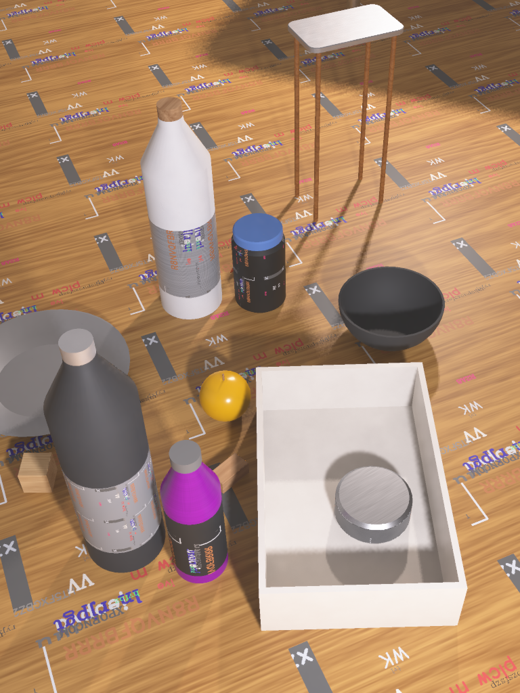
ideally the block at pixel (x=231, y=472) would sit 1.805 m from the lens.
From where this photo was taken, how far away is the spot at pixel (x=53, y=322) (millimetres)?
1198 millimeters.
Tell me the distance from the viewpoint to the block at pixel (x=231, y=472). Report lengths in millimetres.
1006 millimeters.
